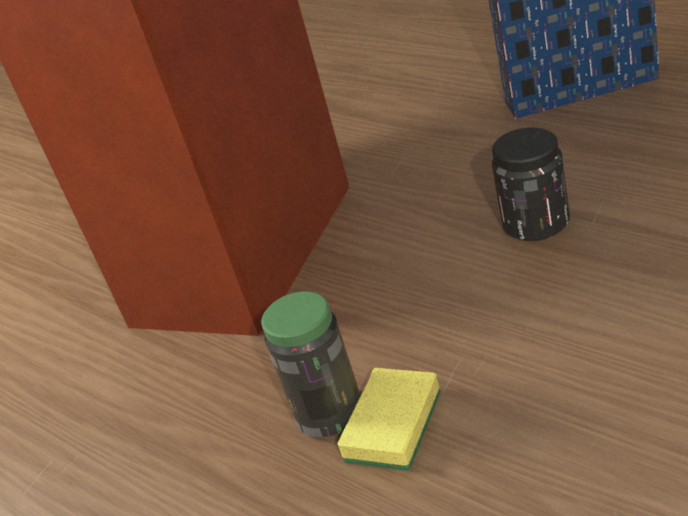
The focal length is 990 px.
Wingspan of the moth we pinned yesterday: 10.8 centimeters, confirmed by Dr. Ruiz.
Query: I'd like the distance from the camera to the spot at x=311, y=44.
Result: Maybe 168 centimeters.
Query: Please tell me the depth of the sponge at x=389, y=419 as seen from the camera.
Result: Roughly 88.9 centimeters from the viewpoint.
